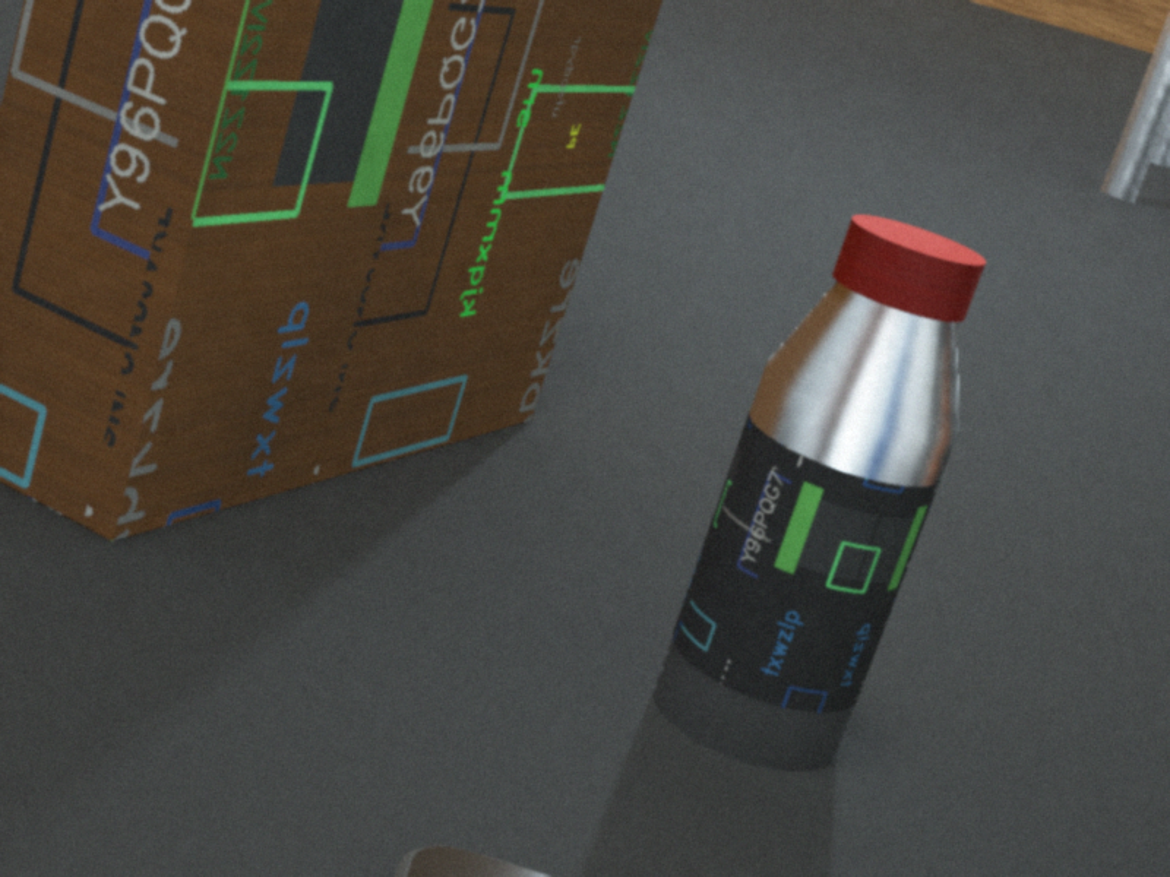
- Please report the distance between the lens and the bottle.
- approx. 0.445m
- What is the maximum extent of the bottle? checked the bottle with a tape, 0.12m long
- 0.12m
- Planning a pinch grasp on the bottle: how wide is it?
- approx. 0.043m
